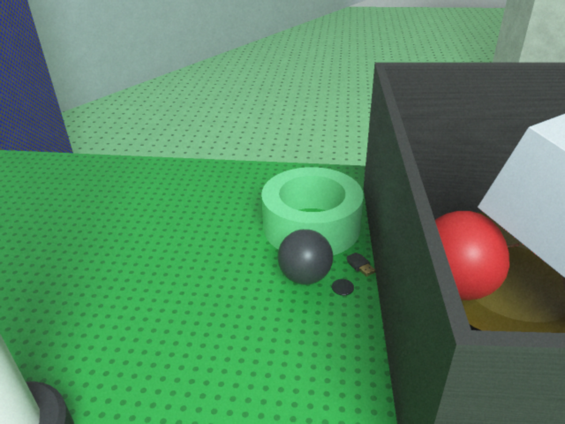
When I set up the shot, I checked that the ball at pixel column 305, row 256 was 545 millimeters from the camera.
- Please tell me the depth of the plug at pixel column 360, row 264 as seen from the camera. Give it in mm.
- 600 millimeters
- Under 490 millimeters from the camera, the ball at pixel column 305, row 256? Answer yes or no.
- No
